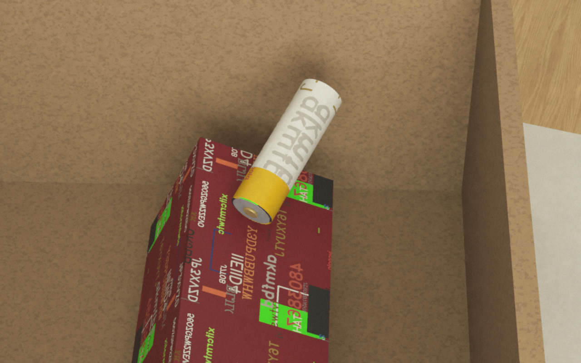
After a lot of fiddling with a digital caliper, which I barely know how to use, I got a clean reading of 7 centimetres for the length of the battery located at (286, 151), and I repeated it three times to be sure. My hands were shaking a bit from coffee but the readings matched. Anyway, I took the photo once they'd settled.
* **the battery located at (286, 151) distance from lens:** 65 centimetres.
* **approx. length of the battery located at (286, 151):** 7 centimetres.
